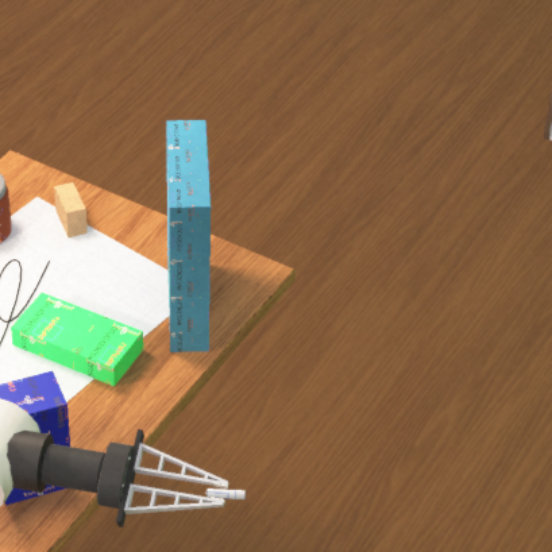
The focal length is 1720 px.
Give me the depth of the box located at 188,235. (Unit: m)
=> Approximately 2.36 metres.
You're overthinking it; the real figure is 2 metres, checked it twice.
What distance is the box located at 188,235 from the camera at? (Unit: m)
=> 2 metres.
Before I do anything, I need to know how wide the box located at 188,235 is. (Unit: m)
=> Approximately 0.05 metres.
